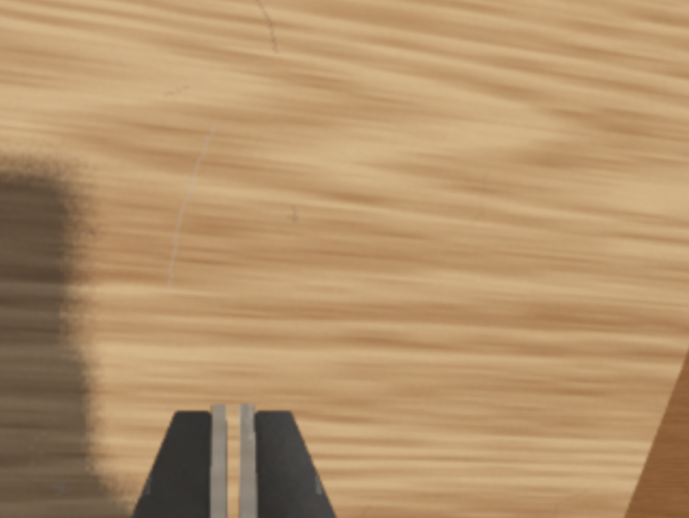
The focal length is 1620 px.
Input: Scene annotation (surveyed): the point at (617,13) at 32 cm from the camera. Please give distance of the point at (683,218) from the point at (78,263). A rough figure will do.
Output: 13 cm
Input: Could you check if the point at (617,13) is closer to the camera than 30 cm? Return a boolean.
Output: false
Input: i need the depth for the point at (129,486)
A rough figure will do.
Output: The depth is 32 cm.
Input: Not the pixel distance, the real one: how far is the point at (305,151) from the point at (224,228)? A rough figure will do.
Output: 2 cm
